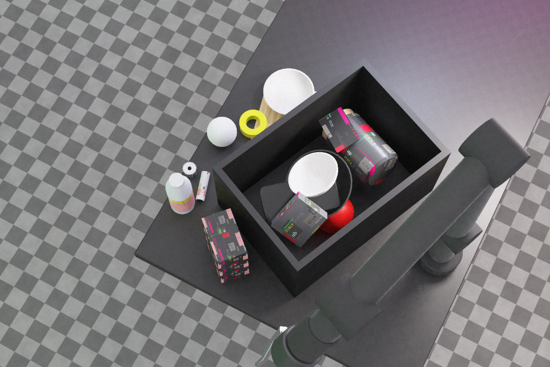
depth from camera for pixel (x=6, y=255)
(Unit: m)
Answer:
2.81 m
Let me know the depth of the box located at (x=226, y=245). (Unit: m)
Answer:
1.77 m
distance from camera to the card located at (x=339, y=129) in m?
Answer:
1.85 m
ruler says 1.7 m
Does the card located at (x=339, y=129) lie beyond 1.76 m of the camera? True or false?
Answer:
False
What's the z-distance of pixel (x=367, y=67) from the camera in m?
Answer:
1.69 m
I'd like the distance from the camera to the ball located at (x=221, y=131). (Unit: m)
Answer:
1.8 m
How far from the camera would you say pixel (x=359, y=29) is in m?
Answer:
1.94 m
